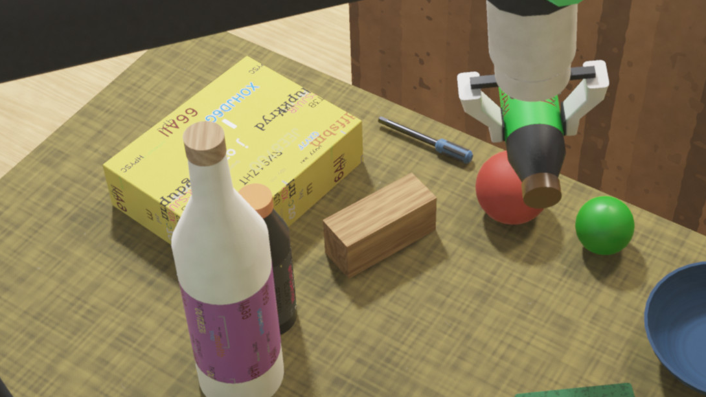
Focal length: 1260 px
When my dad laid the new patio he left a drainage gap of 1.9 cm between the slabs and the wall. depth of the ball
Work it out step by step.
Real size ≈ 5.5 cm
Opposite edges: (575, 225), (634, 225)
Size in pixels = 634 − 575 = 59 px
Distance = focal length × real size ÷ size in pixels = 1260 × 5.5 ÷ 59 = 117.5 cm
